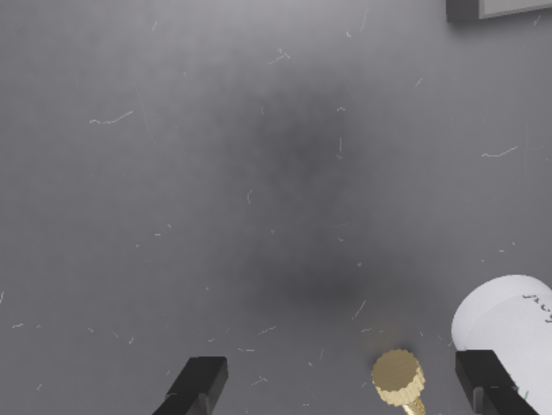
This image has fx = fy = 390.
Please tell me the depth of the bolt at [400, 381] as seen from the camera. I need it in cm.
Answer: Approximately 17.9 centimeters.
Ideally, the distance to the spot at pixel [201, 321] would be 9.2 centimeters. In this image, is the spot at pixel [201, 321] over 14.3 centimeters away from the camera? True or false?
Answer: True.
